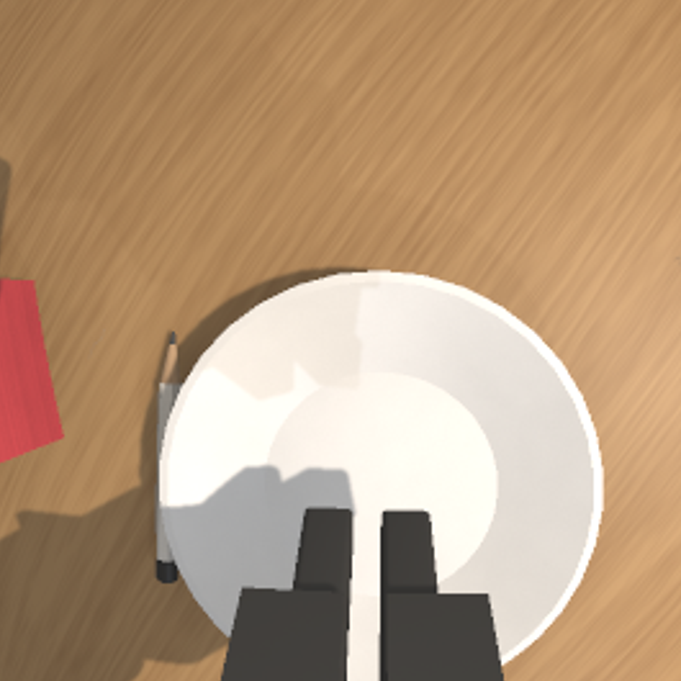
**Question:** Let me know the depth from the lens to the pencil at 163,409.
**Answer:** Approx. 207 millimeters.

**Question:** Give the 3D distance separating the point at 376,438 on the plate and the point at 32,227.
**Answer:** Approx. 155 millimeters.

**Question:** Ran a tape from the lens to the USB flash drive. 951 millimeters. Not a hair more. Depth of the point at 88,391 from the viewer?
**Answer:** Approx. 219 millimeters.

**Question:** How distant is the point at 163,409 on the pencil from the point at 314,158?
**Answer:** Approx. 100 millimeters.

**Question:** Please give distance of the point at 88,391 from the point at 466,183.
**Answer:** Approx. 154 millimeters.

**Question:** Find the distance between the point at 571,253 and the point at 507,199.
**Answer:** Approx. 28 millimeters.

